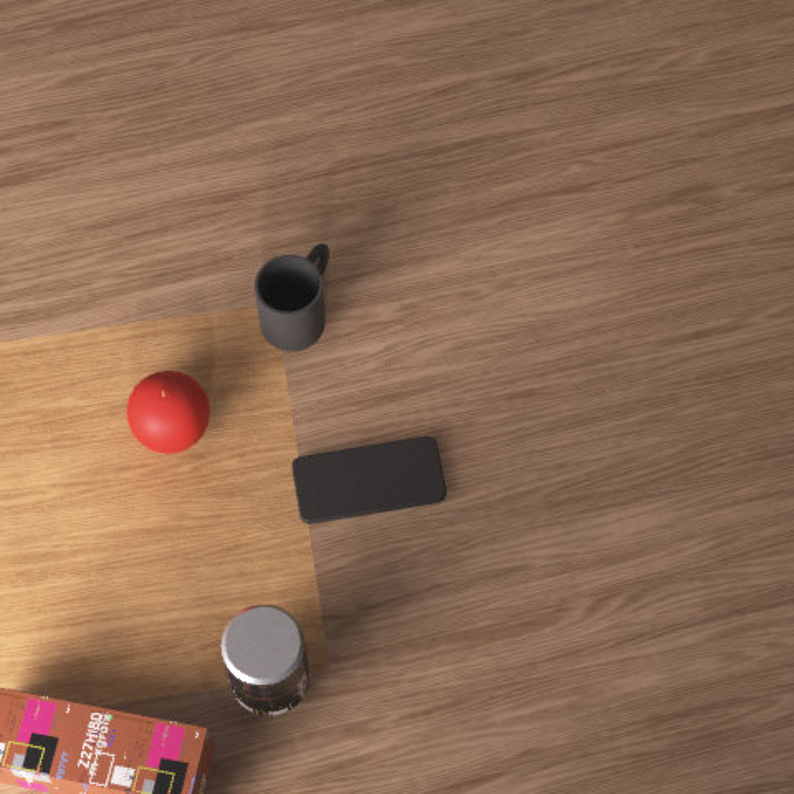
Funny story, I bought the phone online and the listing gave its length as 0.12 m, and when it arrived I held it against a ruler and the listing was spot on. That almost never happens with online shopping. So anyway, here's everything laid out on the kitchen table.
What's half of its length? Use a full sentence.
That comes to 0.06 m.
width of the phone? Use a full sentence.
In reality, the phone is 0.06 m wide.
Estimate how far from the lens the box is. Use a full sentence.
Along the camera's viewing axis, the box is 1.45 m out.
